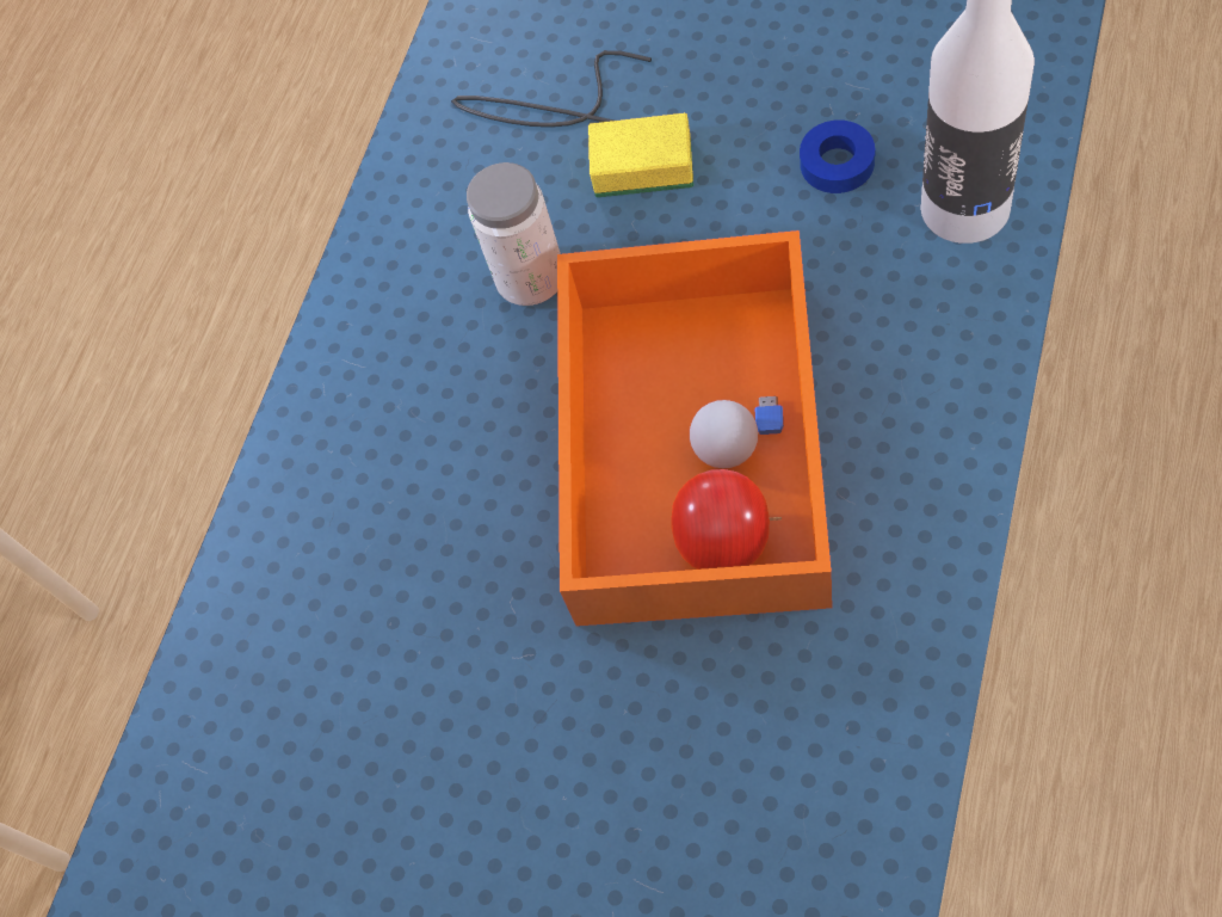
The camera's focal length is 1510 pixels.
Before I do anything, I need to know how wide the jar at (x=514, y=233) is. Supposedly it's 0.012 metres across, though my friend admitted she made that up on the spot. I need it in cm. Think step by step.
Distance ≈ 124.0 cm
Edge pixels: (480, 245), (550, 222)
Apparent span = √((550 - 480)² + (245 - 222)²) = 74 px
Actual span = distance · apparent span / focal length = 124.0 · 74 / 1510 = 6.1 cm
